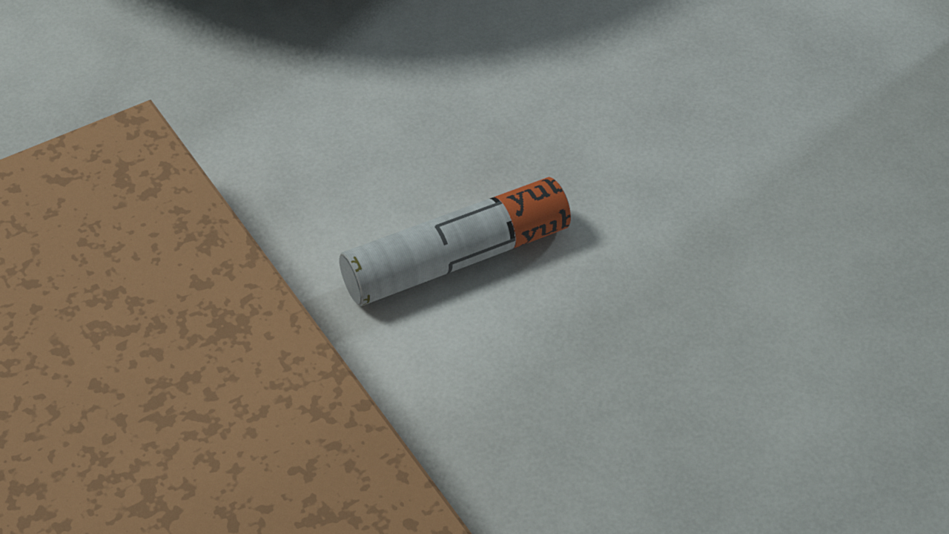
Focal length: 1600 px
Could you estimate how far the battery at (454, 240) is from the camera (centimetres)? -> Roughly 29.6 cm
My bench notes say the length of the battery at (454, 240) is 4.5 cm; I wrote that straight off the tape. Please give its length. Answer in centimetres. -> 4.5 cm
